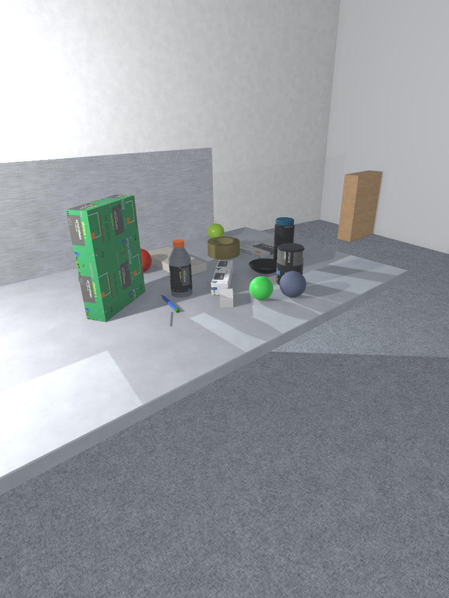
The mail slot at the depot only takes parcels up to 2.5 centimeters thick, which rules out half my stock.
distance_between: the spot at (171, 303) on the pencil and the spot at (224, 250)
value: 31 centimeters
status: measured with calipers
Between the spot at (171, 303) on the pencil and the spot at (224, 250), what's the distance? 31 centimeters
